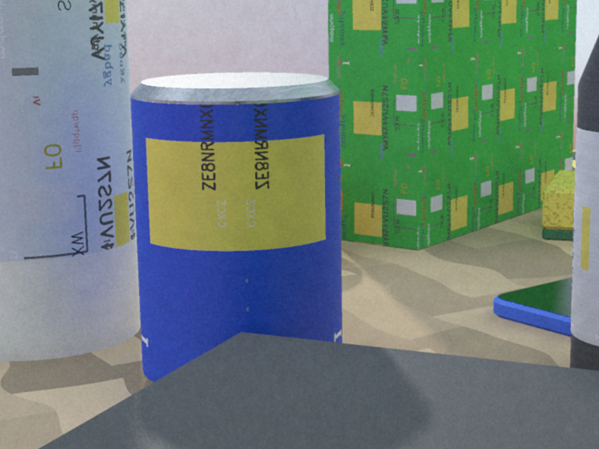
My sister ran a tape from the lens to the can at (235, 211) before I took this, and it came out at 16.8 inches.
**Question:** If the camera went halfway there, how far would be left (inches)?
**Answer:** 8.4

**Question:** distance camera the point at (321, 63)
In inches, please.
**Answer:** 186

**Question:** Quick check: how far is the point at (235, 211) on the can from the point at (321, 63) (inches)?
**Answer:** 170.9

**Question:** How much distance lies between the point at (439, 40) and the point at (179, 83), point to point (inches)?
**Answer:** 10.6

